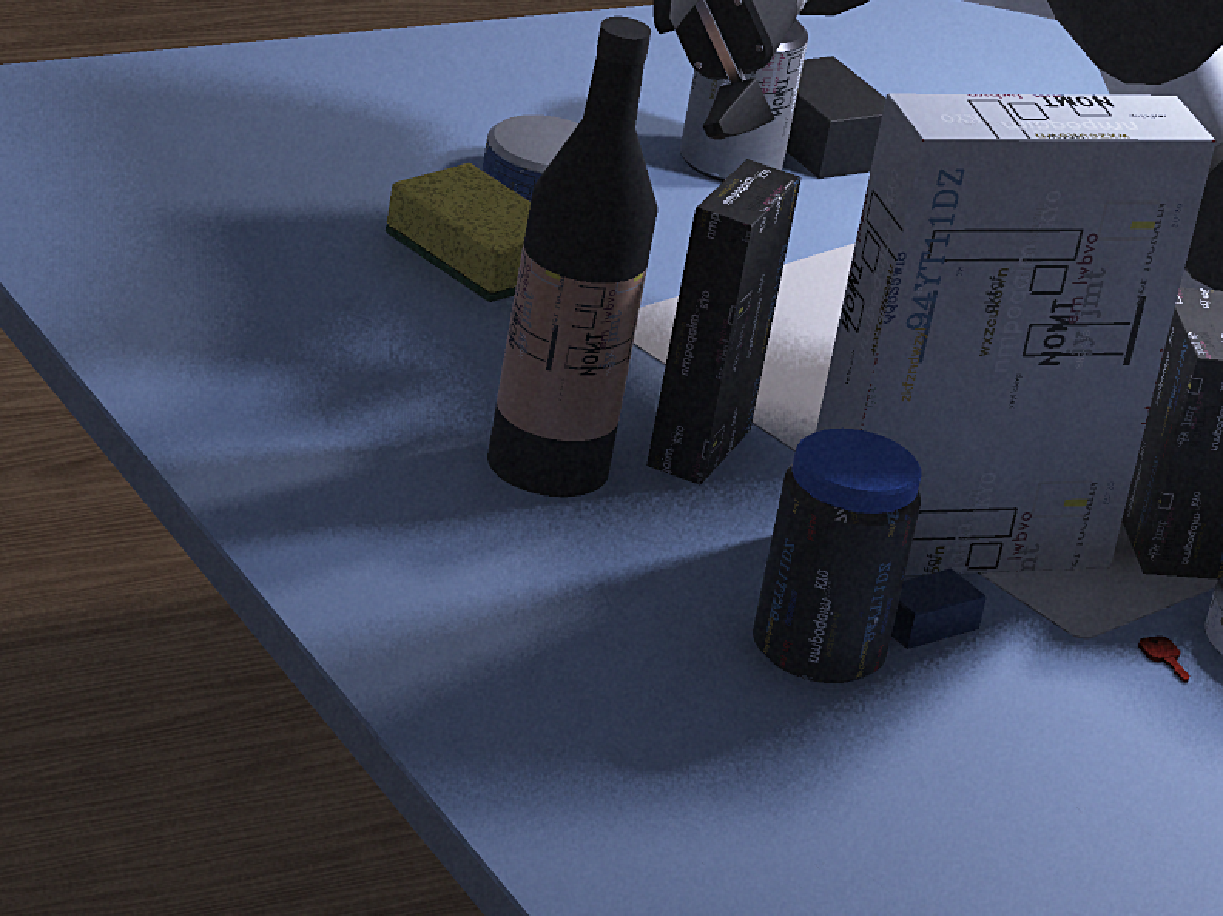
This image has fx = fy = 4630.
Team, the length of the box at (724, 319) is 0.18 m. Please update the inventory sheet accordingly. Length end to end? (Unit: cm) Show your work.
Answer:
Real size = 18.0 cm (as stated)
Answer: 18.0 cm
